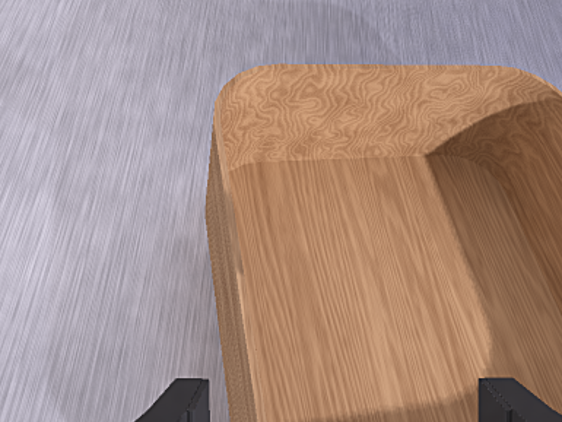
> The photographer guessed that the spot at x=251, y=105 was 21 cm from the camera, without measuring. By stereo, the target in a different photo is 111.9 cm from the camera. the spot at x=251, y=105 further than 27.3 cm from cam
yes
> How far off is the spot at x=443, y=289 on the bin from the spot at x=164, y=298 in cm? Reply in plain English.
They're about 17.1 cm apart.
